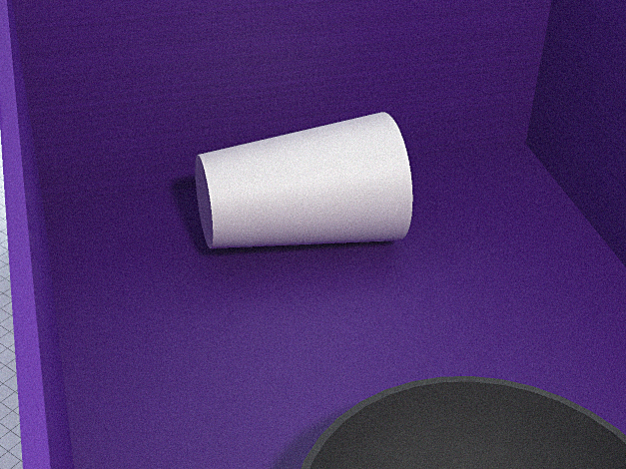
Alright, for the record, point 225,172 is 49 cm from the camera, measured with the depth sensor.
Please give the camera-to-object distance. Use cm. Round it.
49 cm
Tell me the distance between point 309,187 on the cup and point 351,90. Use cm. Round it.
10 cm
